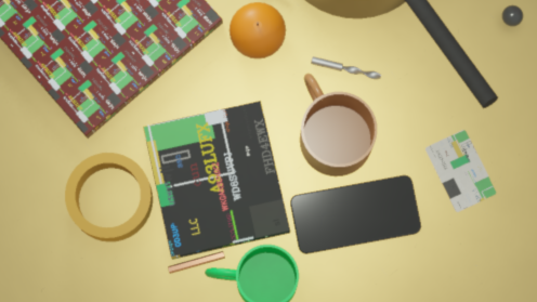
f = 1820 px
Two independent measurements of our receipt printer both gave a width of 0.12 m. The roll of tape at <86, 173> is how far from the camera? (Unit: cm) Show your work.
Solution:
True size ≈ 10.4 cm
Edges: (77, 165), (140, 228)
Size in pixels = √((140 - 77)² + (228 - 165)²) = 89 px
Distance from the camera = focal length · true size / size in pixels = 1820 · 10.4 / 89 = 212.7 cm
